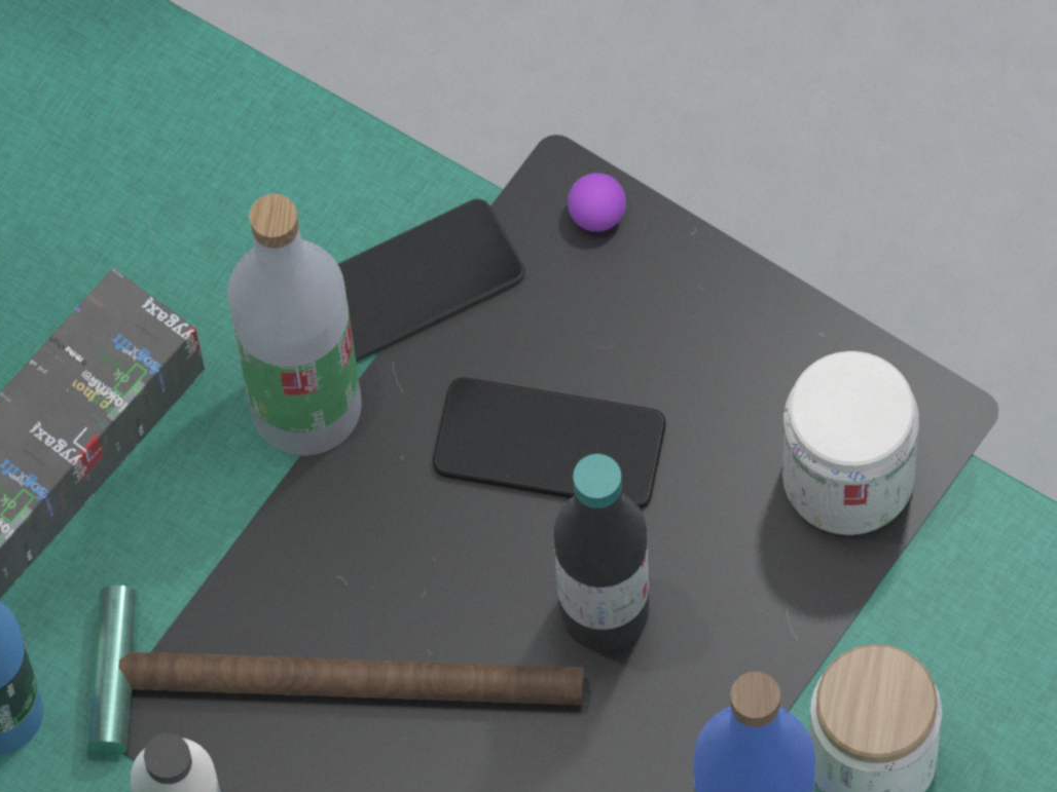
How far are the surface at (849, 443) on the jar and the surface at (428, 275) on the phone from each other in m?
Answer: 0.35
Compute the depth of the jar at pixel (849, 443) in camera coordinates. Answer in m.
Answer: 3.68
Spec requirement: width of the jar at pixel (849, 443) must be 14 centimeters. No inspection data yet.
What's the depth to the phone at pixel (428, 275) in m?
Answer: 3.87
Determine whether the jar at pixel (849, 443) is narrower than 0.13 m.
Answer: yes
